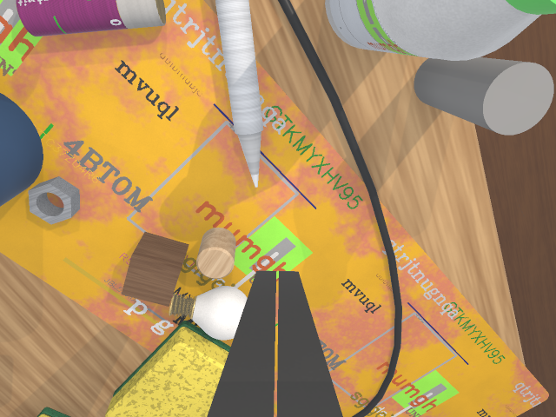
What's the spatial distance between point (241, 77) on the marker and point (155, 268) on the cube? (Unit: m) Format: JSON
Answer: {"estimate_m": 0.132}
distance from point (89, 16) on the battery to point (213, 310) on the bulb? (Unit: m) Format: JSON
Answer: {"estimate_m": 0.191}
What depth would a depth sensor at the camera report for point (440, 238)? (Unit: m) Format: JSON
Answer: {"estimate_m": 0.285}
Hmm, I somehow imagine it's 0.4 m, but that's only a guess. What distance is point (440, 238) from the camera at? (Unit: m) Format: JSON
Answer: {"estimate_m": 0.285}
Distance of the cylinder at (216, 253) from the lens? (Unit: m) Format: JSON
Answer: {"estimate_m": 0.244}
